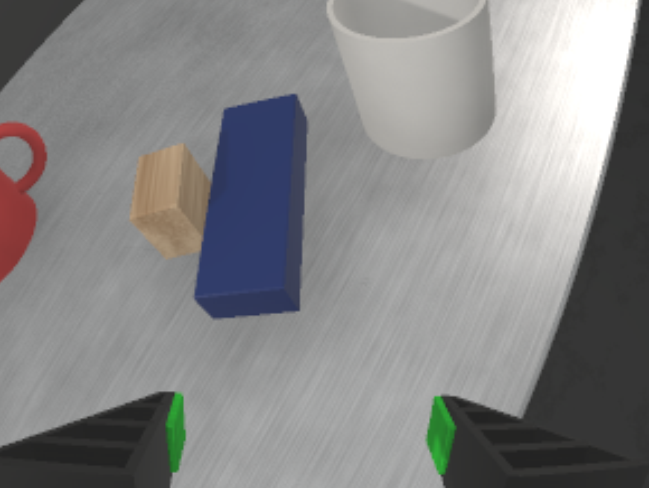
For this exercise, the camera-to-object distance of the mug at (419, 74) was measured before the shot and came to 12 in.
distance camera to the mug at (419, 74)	12 in
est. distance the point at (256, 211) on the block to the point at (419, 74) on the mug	5 in
